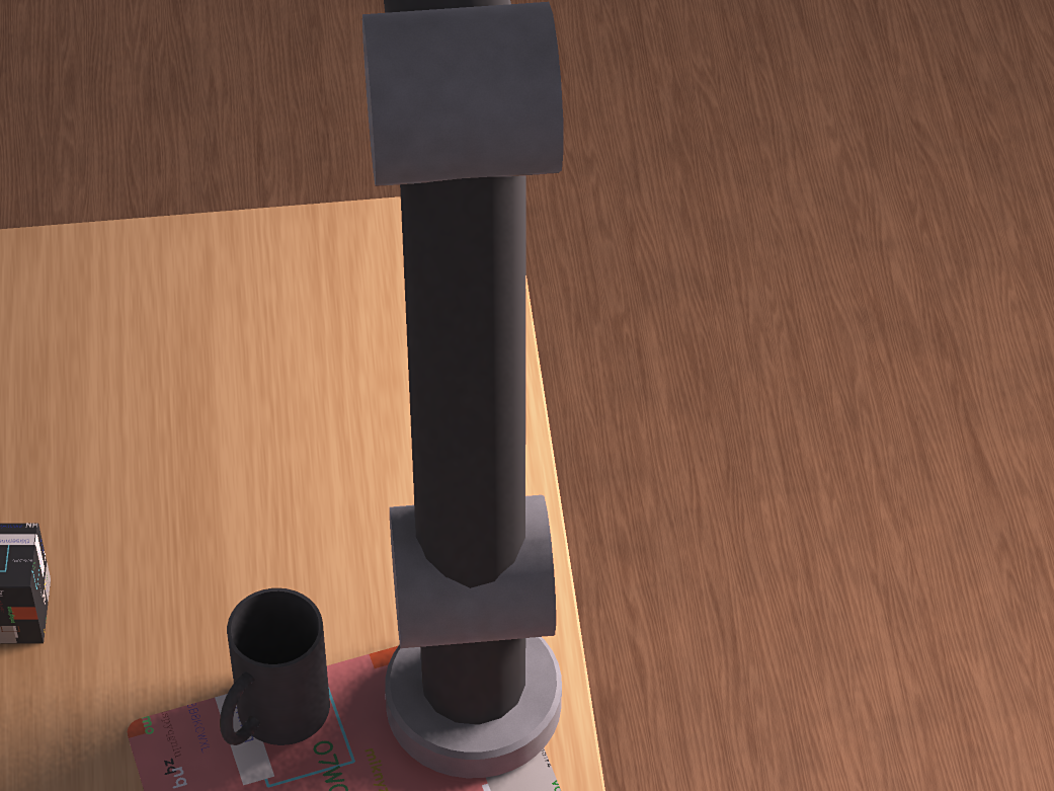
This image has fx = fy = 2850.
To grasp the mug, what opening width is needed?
0.07 m
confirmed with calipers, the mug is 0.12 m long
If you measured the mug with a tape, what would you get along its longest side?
0.12 m
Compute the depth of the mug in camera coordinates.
2.09 m
